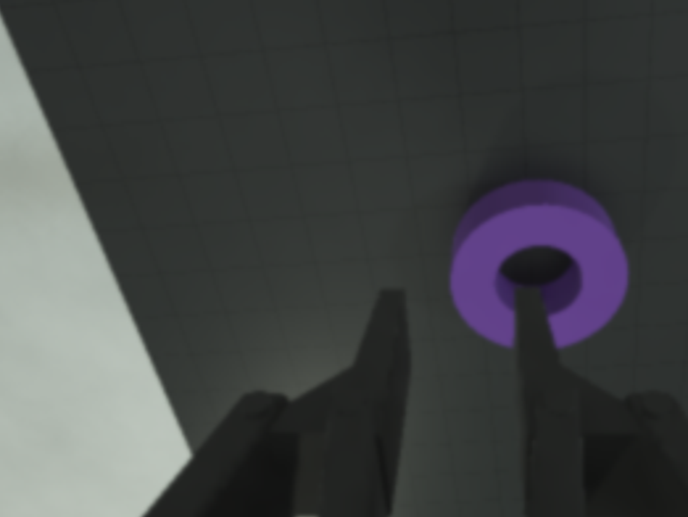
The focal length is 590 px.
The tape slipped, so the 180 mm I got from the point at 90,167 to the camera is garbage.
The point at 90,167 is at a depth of 236 mm.
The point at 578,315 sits 209 mm from the camera.
